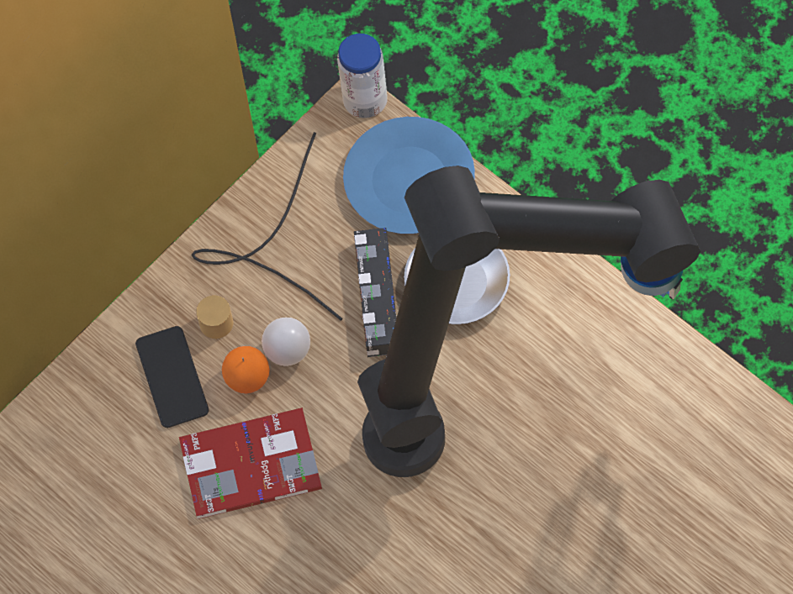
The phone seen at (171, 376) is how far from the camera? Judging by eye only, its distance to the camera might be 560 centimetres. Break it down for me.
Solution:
True span ≈ 6.8 cm
Edges: (149, 384), (195, 369)
Span in the image = sqrt((195 - 149)^2 + (384 - 369)^2) = 48 px
Focal length ≈ 2930 px
Depth = focal length * true span / span in the image = 2930 * 6.8 / 48 = 415.1 cm
